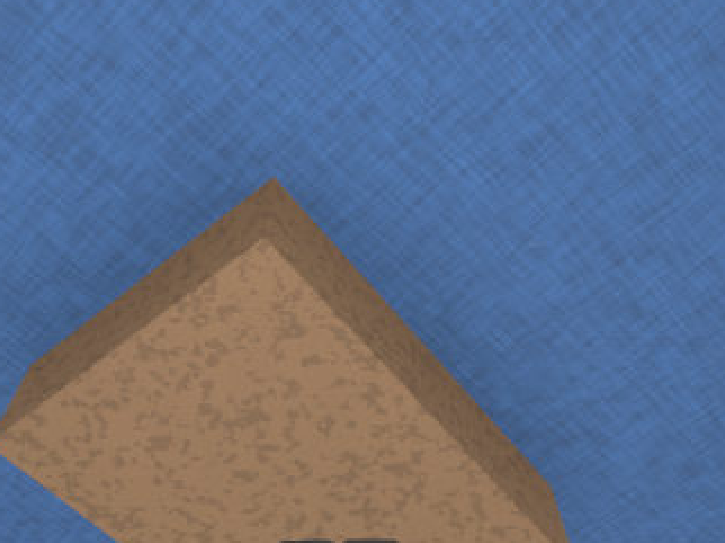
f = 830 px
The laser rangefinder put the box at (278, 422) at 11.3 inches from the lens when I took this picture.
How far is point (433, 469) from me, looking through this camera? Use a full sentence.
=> In camera coordinates, point (433, 469) has a depth of 11.8 inches.
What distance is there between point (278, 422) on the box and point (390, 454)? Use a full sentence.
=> From point (278, 422) on the box to point (390, 454) it is 1.7 inches.
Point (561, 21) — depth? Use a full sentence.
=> Relative to the camera, point (561, 21) sits at a depth of 10.8 inches.
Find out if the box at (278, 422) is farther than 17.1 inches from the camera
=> No
